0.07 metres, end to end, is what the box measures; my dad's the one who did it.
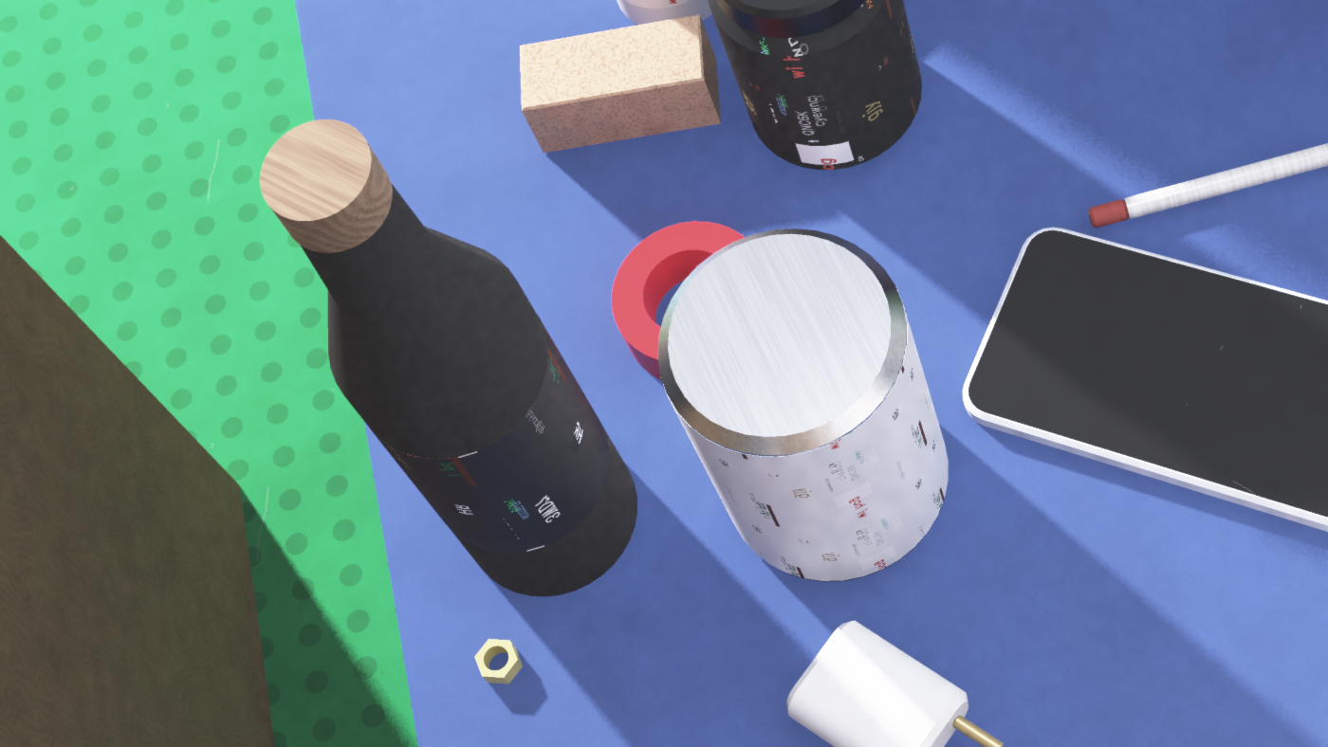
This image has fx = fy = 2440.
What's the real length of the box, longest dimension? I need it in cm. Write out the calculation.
Actual span = 7.0 cm (given)
Answer: 7.0 cm
